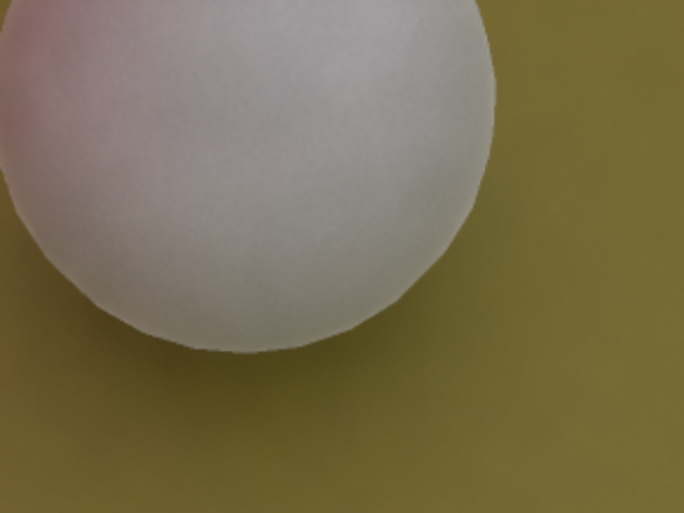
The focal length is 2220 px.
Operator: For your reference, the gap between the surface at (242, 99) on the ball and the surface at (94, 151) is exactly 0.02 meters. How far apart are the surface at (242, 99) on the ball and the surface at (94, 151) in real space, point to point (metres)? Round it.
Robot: From what you told me, 0.02 meters.
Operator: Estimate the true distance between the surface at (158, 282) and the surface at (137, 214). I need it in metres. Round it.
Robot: Straight line: 0.01 meters.
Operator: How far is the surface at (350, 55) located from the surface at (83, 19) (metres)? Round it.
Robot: It comes to 0.03 meters.
